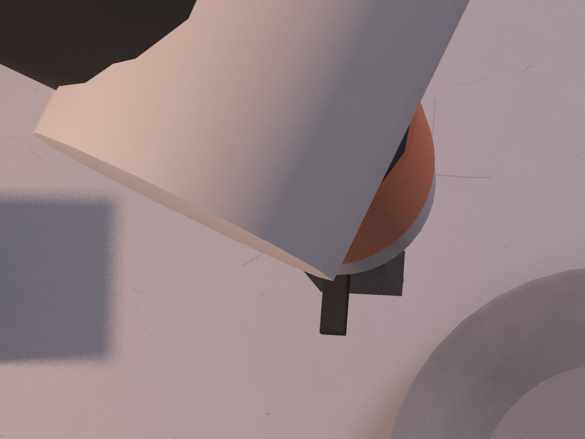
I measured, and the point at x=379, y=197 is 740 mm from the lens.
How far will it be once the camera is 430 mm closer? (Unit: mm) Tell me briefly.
That comes to 310 mm.

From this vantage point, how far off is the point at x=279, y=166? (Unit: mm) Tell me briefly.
Depth: 610 mm.

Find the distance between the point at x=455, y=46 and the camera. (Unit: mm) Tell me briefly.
That's 1218 mm.

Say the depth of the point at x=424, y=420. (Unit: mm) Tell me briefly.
The depth is 1181 mm.

